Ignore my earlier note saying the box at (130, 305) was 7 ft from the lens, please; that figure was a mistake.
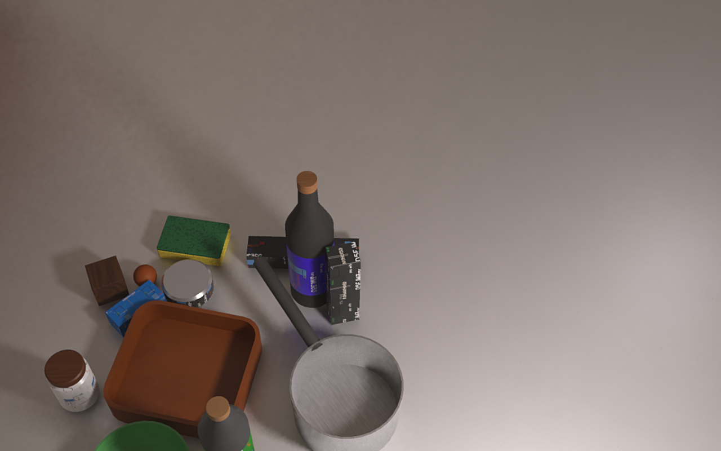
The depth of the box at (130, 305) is 5 ft.
